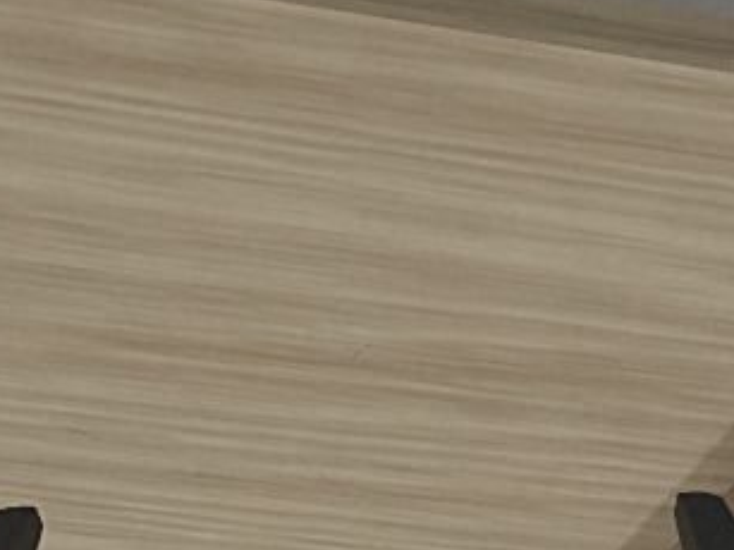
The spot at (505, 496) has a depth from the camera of 279 millimetres.
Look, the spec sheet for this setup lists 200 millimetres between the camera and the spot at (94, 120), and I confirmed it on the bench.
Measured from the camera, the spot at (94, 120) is 200 millimetres away.
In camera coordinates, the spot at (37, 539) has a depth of 122 millimetres.
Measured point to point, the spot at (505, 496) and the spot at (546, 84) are 124 millimetres apart.
